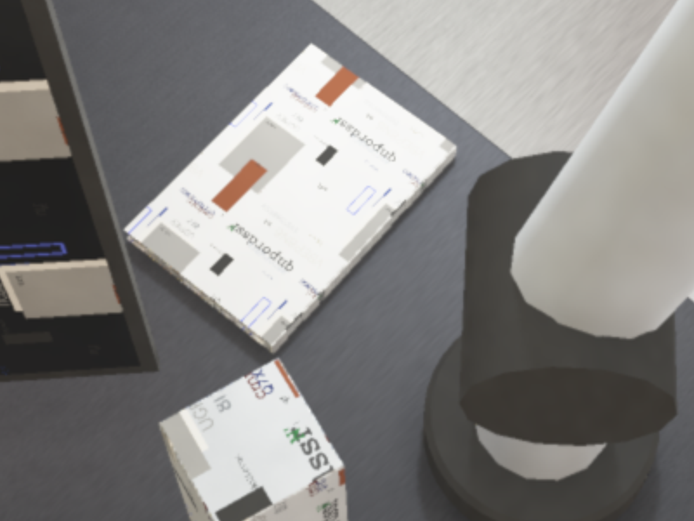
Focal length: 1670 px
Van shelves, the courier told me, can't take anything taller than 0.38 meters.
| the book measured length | 0.19 meters. |
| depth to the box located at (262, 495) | 0.81 meters. |
